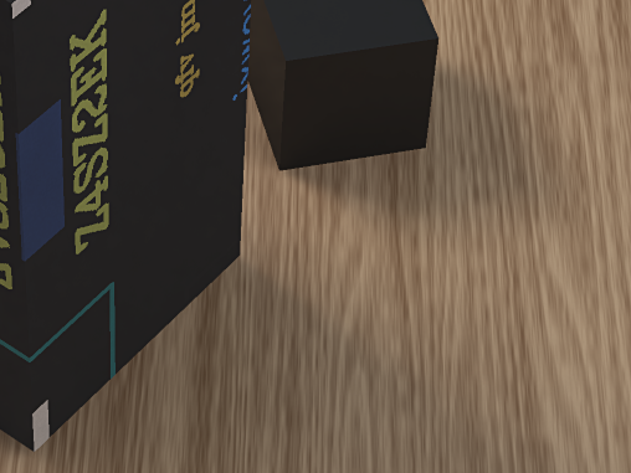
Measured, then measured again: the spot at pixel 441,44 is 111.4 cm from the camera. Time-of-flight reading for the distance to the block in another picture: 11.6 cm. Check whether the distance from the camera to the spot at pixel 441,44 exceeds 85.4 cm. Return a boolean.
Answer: true
